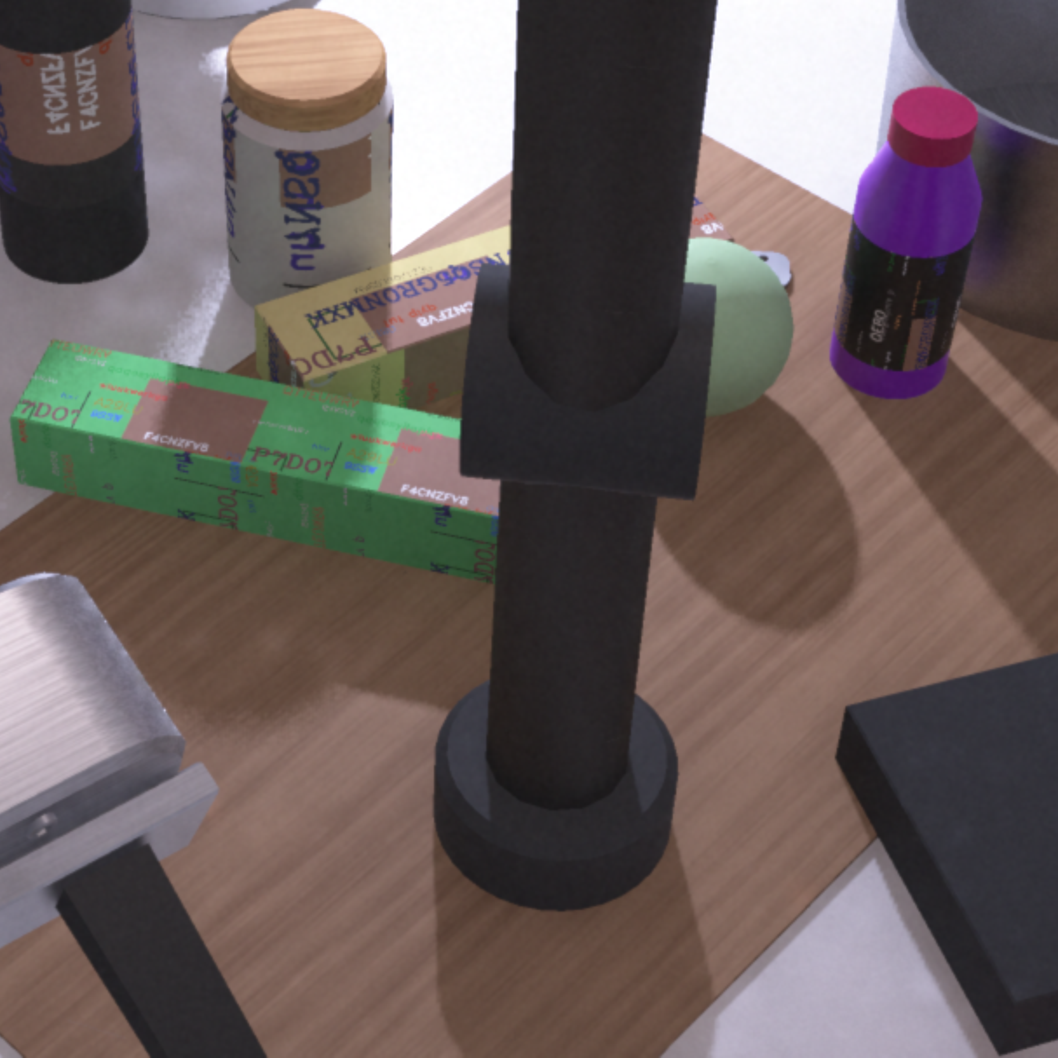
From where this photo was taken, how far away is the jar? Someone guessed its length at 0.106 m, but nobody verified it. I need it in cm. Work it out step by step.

True size ≈ 10.6 cm
Endpoints: (307, 9), (307, 288)
Apparent size = 288 − 9 = 279 px
Focal length ≈ 2620 px
Depth = focal length × true size ÷ apparent size = 2620 × 10.6 ÷ 279 = 99.5 cm
